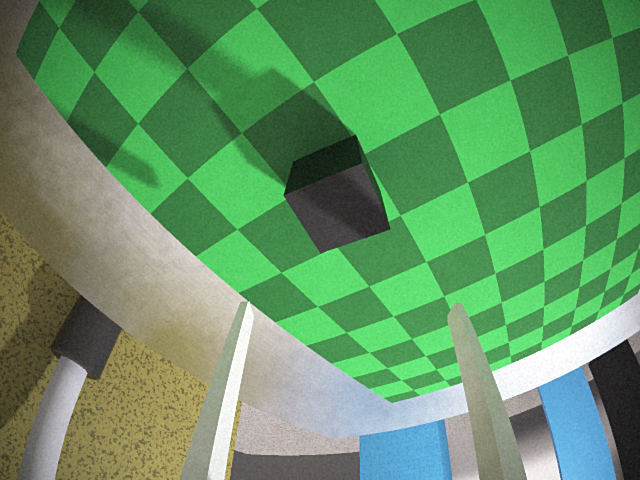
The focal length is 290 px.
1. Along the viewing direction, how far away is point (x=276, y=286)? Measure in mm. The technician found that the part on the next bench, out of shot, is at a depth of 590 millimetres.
170
